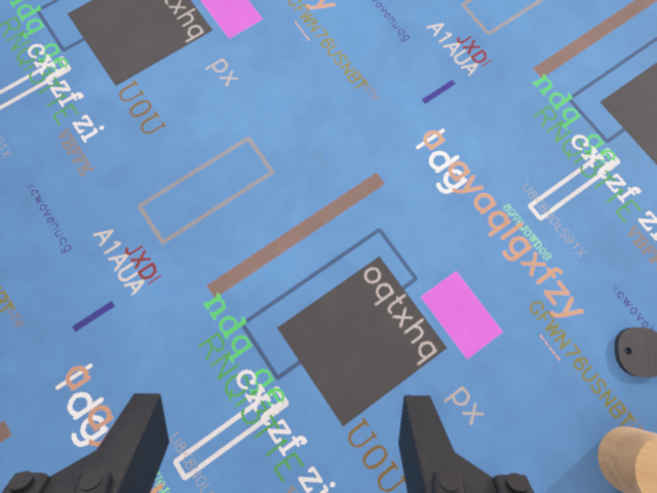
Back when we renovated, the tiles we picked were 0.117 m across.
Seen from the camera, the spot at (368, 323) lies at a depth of 0.25 m.
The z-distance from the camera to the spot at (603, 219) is 0.265 m.
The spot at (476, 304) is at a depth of 0.253 m.
